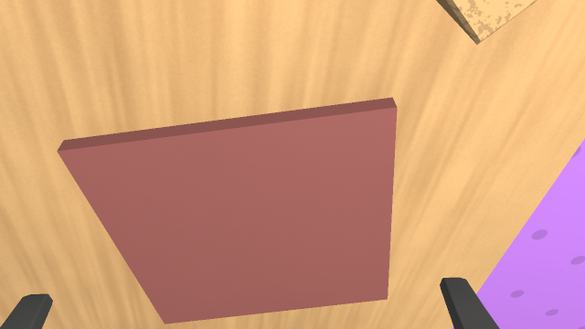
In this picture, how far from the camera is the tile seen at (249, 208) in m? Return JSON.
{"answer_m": 0.141}
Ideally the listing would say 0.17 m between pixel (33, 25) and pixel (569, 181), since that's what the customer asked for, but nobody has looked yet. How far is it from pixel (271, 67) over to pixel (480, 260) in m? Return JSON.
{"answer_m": 0.125}
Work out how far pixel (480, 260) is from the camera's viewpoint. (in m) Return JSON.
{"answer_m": 0.176}
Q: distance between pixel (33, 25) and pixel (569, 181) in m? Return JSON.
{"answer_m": 0.174}
